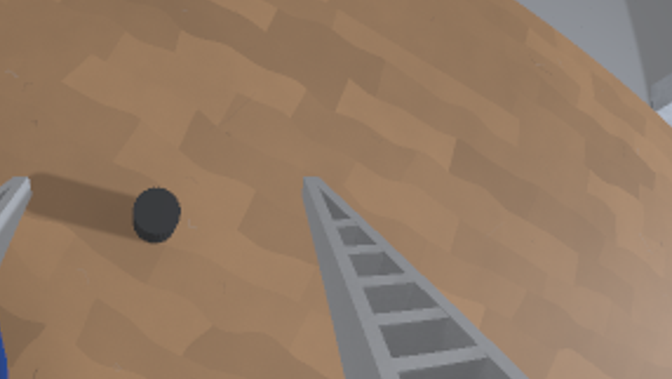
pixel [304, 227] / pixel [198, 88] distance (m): 0.07
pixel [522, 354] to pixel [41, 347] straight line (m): 0.21
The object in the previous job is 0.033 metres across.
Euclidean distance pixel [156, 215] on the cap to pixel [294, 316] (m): 0.07
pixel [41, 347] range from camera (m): 0.16
